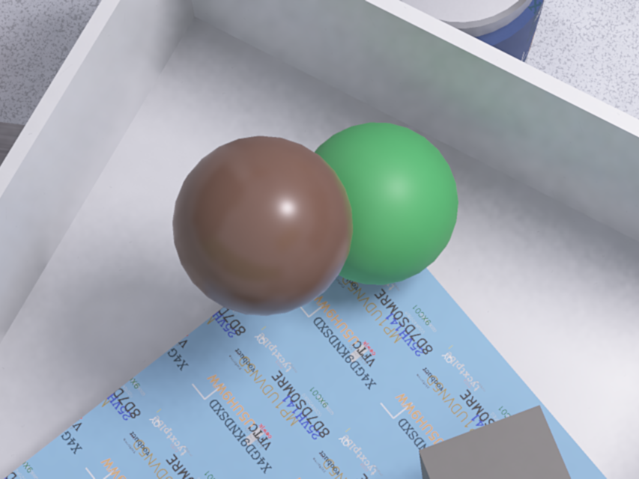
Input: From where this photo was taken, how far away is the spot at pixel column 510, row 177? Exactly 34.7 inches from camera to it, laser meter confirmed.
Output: 34.7 inches
